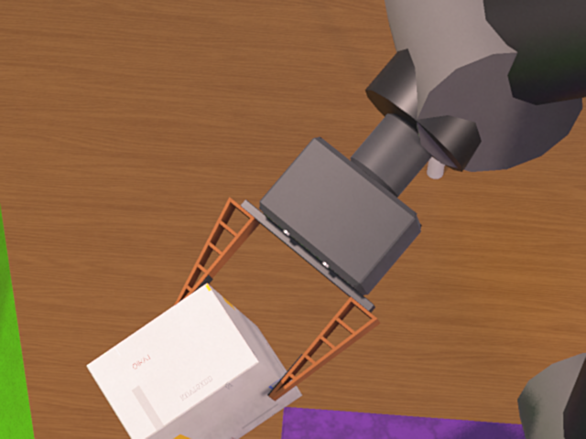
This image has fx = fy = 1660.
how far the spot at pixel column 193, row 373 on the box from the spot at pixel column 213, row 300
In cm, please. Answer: 4.6 cm
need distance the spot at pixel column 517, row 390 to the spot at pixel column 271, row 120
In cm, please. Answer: 69.7 cm
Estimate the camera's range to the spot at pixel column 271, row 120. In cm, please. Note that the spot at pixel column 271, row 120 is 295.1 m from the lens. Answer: Roughly 295.1 cm. The 295.1 m figure must have the wrong number or unit.
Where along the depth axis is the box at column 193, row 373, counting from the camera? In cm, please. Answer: 100.3 cm
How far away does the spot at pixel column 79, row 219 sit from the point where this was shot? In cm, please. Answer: 277.9 cm
